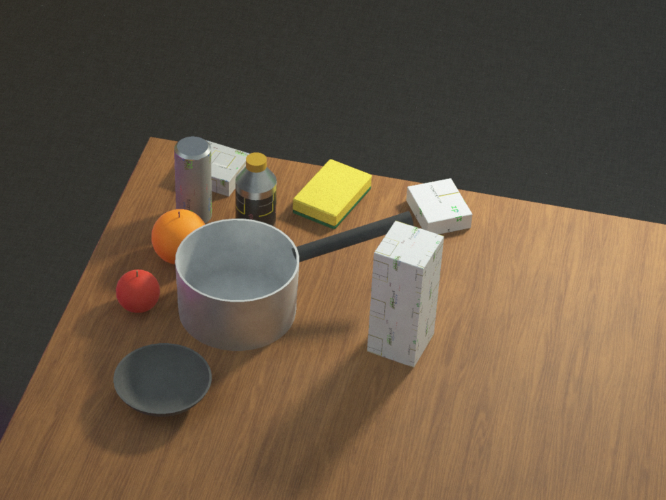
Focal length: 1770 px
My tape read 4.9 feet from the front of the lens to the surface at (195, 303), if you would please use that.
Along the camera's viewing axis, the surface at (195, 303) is 4.9 feet out.
